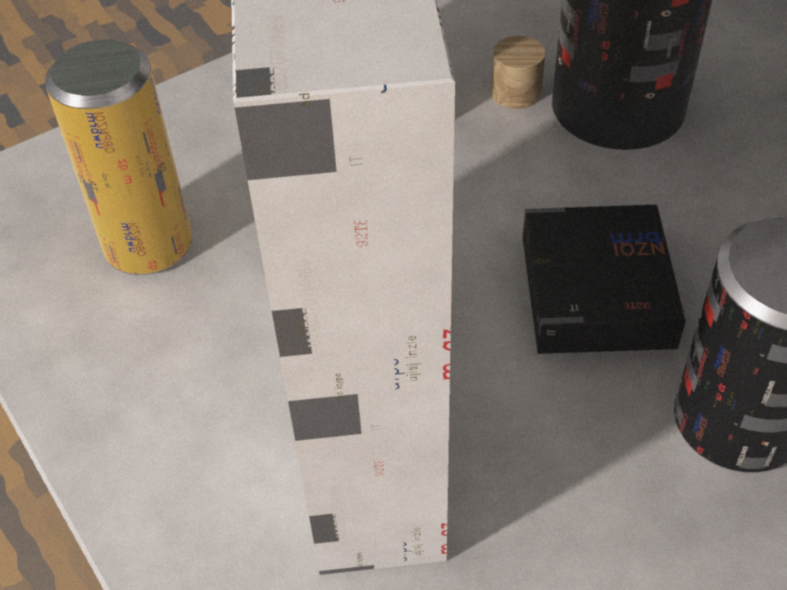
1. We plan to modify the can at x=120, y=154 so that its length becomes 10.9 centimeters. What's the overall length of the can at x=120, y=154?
approx. 13.8 centimeters
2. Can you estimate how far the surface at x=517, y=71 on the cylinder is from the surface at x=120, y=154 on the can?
approx. 26.9 centimeters
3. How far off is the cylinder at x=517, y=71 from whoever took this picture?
approx. 70.2 centimeters
